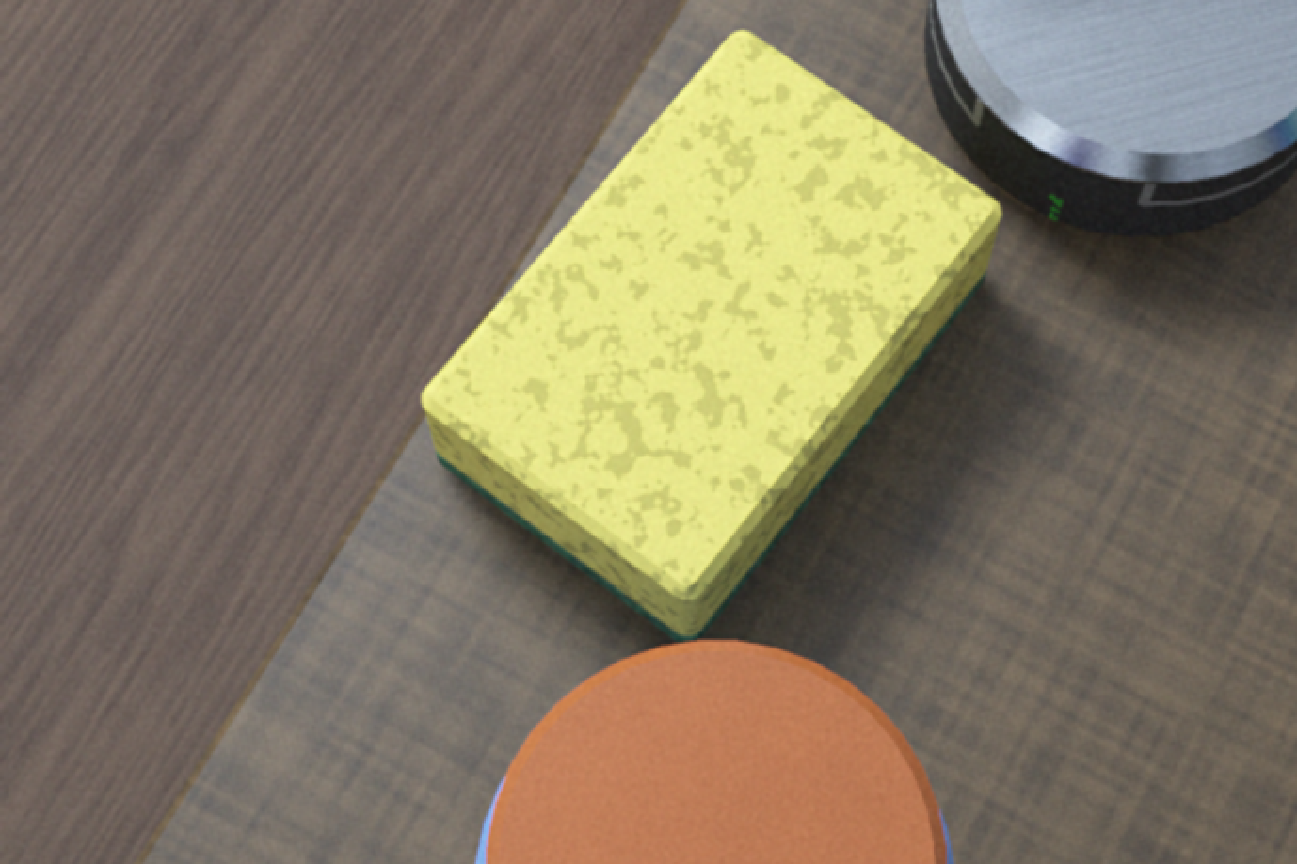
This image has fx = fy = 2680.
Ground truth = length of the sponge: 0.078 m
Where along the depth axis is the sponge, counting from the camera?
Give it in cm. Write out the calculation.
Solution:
Physical size ≈ 7.8 cm (as stated)
Edges: (542, 540), (876, 120)
Size in pixels = √((876 − 542)² + (540 − 120)²) = 537 px
Distance = focal length × physical size ÷ size in pixels = 2680 × 7.8 ÷ 537 = 38.9 cm
